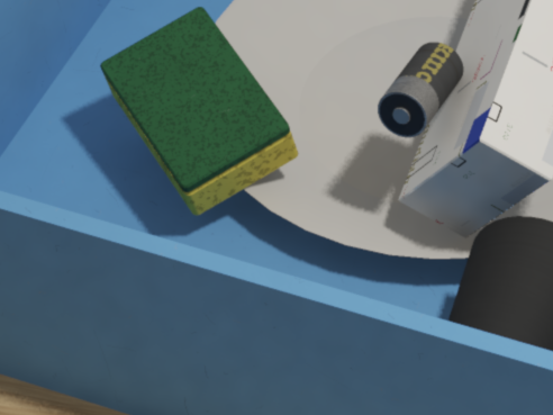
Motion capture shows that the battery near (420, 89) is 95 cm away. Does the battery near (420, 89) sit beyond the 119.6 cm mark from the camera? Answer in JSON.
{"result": false}
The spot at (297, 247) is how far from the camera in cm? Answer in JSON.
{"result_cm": 99.9}
